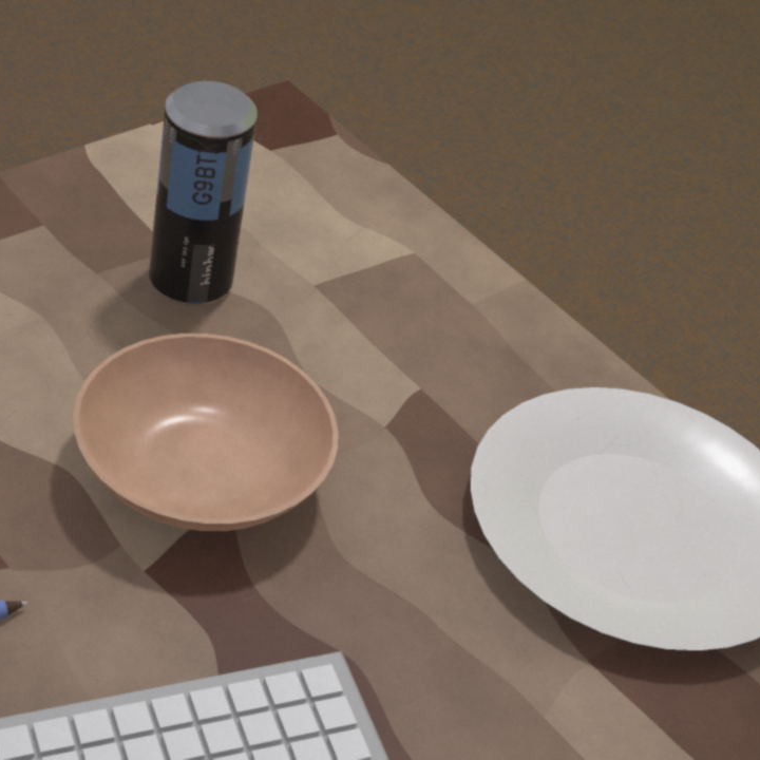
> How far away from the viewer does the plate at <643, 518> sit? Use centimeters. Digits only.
90
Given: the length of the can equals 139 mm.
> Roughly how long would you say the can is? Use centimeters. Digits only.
13.9
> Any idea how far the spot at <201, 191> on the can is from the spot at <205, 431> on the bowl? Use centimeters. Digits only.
13.9
